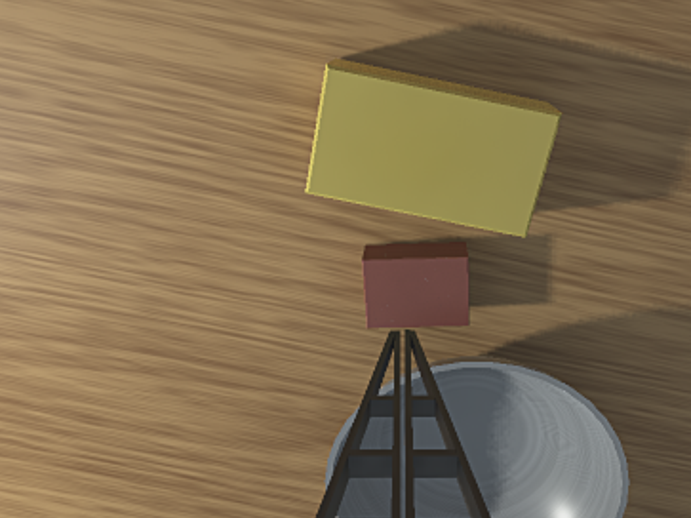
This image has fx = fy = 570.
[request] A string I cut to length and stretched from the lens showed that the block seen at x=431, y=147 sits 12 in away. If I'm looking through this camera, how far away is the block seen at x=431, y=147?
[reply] 12 in
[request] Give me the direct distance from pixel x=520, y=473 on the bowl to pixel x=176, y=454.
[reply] about 10.2 in
